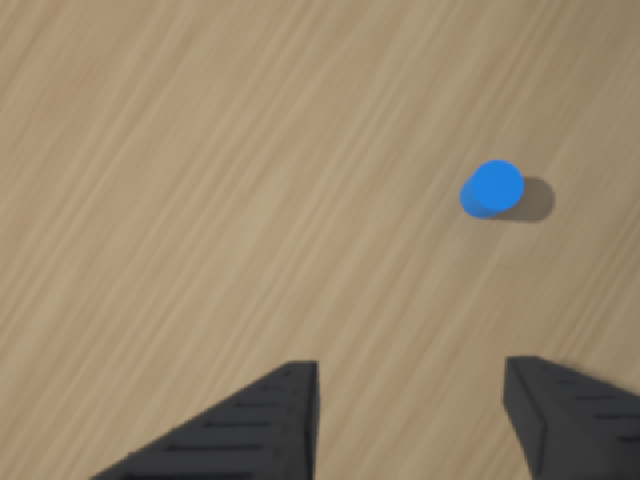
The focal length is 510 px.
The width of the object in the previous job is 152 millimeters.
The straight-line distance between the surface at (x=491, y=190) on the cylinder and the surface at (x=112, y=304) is 174 millimeters.
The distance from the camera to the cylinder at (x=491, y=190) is 191 millimeters.
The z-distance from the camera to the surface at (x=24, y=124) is 250 millimeters.
